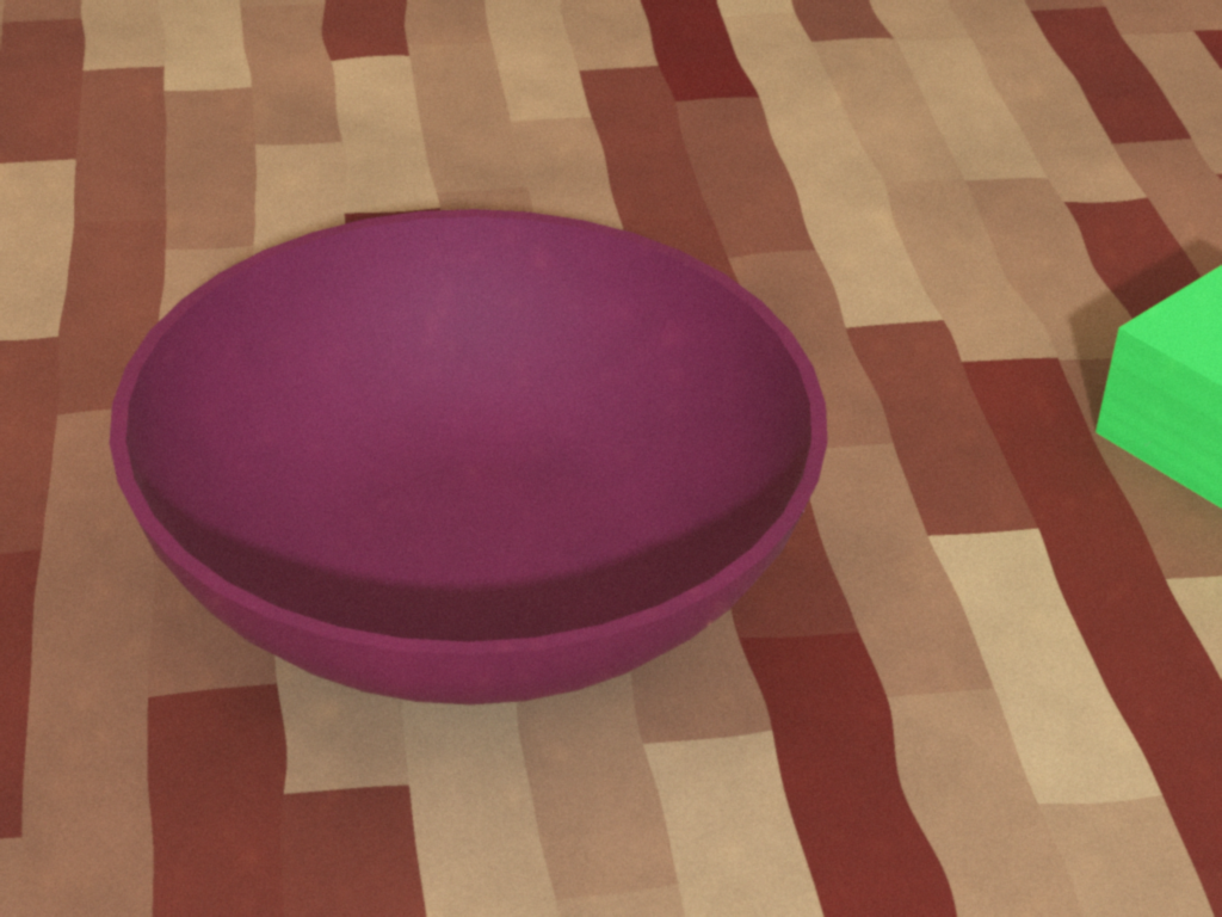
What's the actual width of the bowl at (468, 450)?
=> 130 millimetres wide.
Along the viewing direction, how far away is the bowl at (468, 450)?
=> Around 457 millimetres.
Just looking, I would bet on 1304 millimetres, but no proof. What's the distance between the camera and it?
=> Looks like 457 millimetres.
